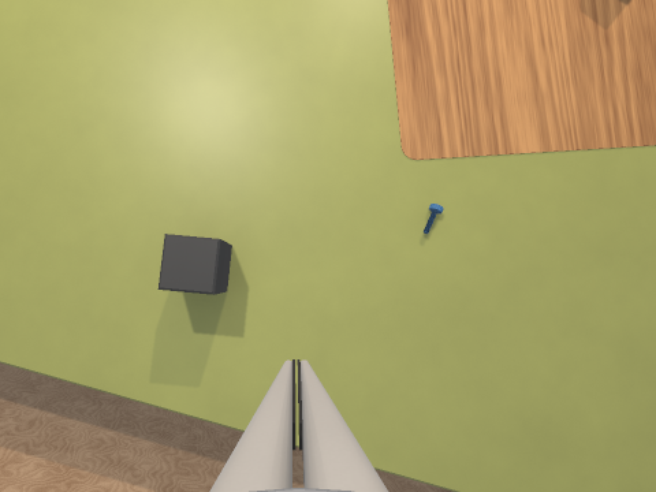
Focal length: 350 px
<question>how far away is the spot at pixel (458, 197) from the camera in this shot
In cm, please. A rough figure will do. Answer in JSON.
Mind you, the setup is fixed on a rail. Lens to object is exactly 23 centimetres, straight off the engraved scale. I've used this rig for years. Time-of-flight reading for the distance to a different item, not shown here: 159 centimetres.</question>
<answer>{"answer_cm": 23}</answer>
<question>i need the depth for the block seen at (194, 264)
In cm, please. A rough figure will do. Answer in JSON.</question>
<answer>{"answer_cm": 17}</answer>
